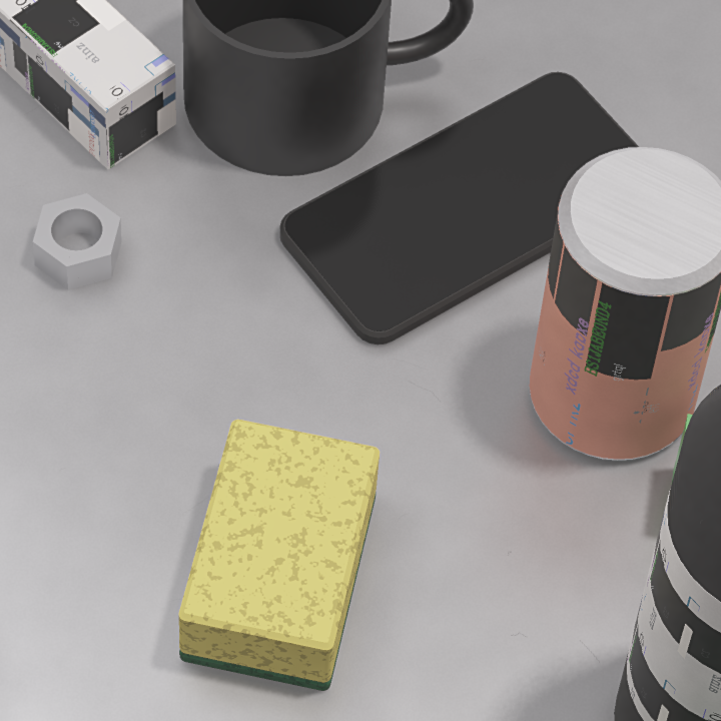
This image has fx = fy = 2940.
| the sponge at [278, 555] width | 5.9 cm |
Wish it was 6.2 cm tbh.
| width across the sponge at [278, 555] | 5.9 cm |
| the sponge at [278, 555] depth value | 108.1 cm |
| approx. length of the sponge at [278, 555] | 9.4 cm |
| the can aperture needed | 6.4 cm |
